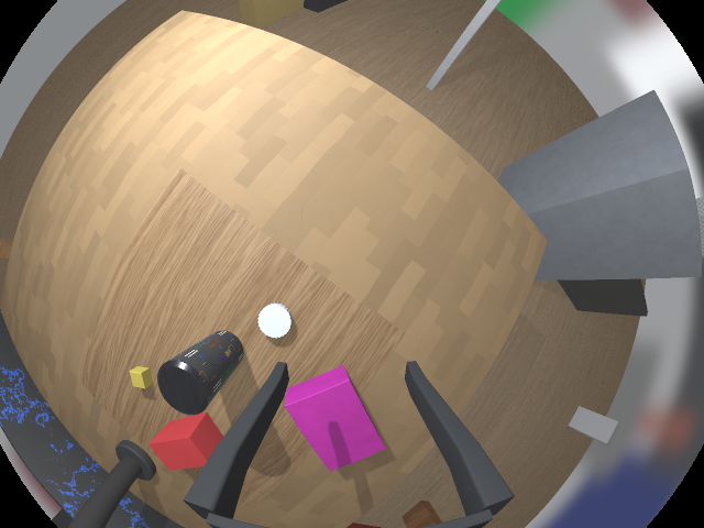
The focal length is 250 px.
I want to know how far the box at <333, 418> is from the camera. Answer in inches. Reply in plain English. The range from the camera to the box at <333, 418> is 10 in.
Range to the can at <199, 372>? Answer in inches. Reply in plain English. The z-distance from the camera to the can at <199, 372> is 6.4 in.
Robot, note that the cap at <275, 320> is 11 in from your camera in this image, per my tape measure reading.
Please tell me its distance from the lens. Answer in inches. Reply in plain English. Measured from the camera, the cap at <275, 320> is 11 in away.
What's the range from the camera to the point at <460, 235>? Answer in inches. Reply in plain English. The point at <460, 235> is at a depth of 13.6 in.
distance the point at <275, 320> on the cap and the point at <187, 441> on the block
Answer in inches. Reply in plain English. The 3D distance between the point at <275, 320> on the cap and the point at <187, 441> on the block comes to 8.1 in.
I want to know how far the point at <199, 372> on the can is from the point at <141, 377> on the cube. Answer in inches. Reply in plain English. Straight-line distance, the point at <199, 372> on the can to the point at <141, 377> on the cube: 7.9 in.
